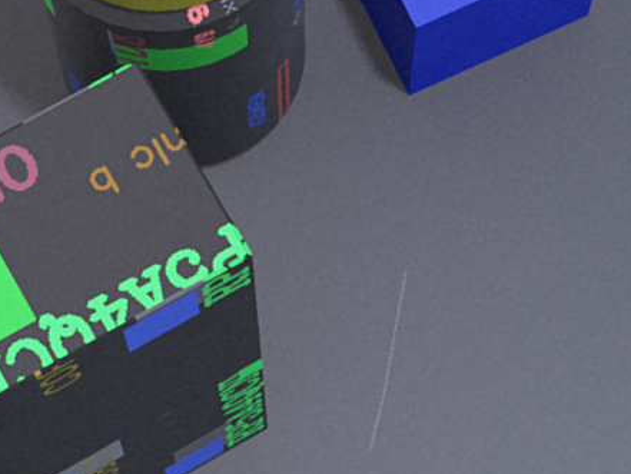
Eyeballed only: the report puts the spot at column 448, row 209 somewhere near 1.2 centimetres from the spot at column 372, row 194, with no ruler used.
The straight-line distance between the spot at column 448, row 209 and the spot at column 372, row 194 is 2.3 centimetres.
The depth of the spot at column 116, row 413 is 66.3 centimetres.
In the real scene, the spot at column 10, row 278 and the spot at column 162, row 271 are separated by 3.4 centimetres, point to point.
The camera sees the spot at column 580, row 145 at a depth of 80.9 centimetres.
